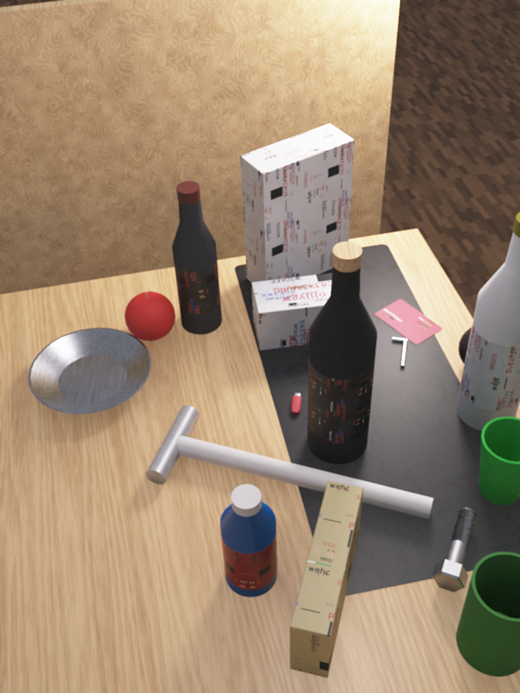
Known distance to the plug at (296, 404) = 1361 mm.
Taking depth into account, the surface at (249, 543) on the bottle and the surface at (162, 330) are 522 mm apart.
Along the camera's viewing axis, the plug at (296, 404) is 1361 mm out.
